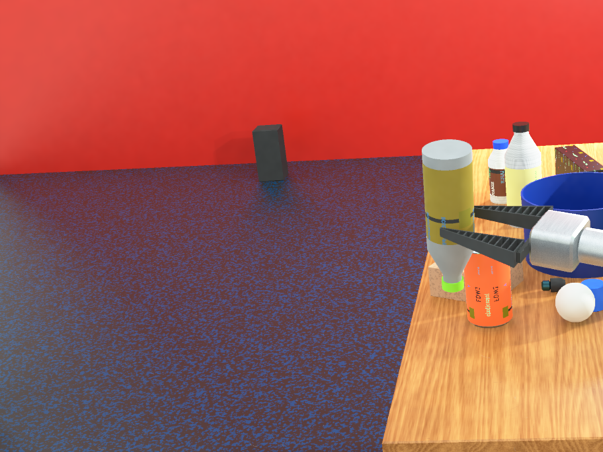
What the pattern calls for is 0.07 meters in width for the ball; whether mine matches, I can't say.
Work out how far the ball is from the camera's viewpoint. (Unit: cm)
146
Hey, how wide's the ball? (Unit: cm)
5
